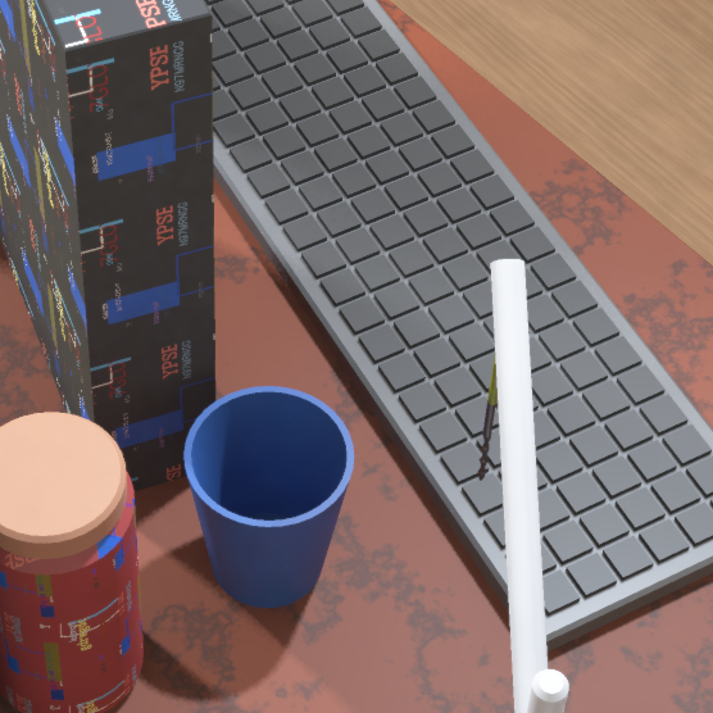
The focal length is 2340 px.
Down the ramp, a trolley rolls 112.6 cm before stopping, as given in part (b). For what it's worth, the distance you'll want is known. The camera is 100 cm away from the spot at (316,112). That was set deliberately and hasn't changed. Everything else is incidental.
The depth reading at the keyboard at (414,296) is 94.3 cm.
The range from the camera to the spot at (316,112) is 100 cm.
